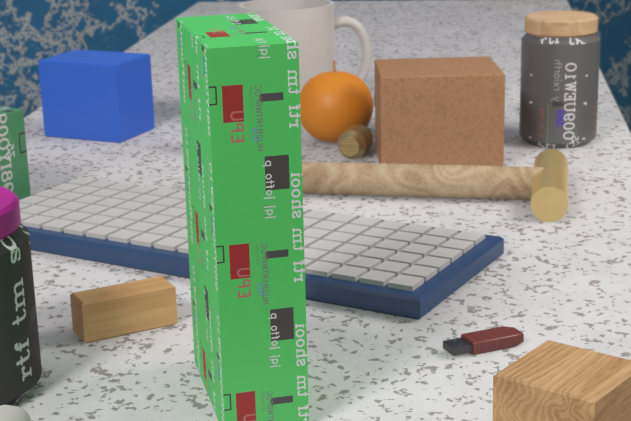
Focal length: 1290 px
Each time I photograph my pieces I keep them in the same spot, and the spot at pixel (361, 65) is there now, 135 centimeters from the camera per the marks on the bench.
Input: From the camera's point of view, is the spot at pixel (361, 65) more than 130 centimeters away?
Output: yes
